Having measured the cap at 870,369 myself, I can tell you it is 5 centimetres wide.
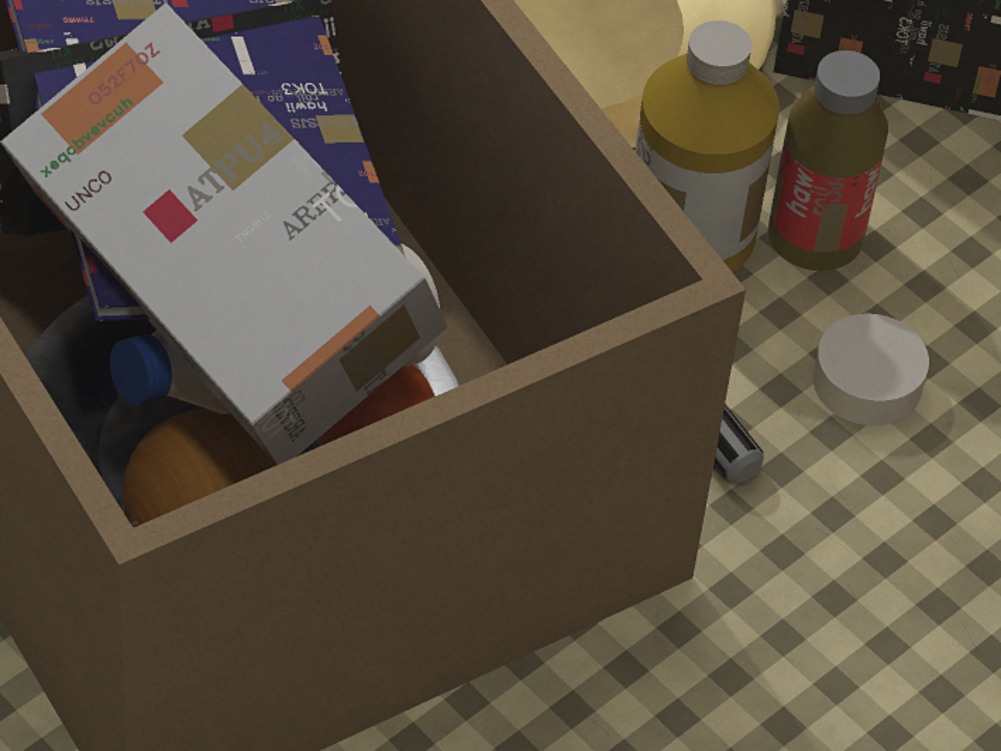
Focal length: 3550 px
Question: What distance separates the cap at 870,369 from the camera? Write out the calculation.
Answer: Actual span ≈ 5.0 cm (your figure)
Endpoints: (817, 357), (923, 381)
Span in the image = √((923 − 817)² + (381 − 357)²) = 109 px
Depth = focal length × actual span ÷ span in the image = 3550 × 5.0 ÷ 109 = 162.8 cm
